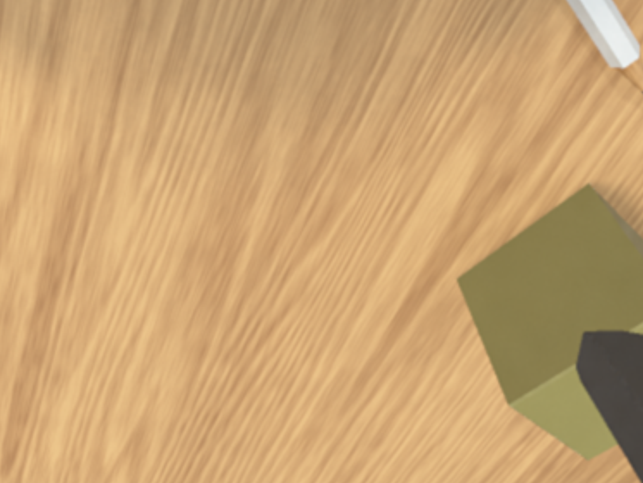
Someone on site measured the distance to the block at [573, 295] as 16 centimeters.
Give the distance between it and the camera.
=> 16 centimeters
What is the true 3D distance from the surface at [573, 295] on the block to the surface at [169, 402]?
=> 10.8 centimeters
